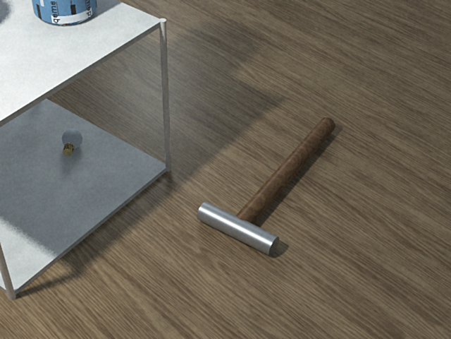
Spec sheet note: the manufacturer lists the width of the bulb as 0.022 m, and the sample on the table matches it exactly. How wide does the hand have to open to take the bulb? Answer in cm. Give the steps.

Actual size = 2.2 cm (as stated)
So the width is 2.2 cm.
